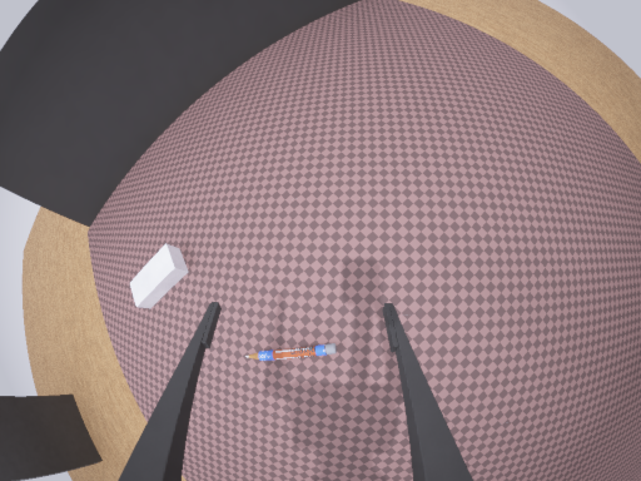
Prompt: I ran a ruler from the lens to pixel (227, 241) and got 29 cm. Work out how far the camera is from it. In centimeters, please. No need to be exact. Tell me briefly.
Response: The distance from the camera to pixel (227, 241) is 29 cm.

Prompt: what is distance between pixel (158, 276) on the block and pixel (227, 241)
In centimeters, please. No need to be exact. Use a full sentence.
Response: Measured in 3D, the distance from pixel (158, 276) on the block to pixel (227, 241) is 11 cm.

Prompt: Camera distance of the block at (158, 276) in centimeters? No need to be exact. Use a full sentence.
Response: The range from the camera to the block at (158, 276) is 27 cm.

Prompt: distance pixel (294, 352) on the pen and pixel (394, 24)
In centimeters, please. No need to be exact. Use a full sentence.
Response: Measured point to point, pixel (294, 352) on the pen and pixel (394, 24) are 58 cm apart.

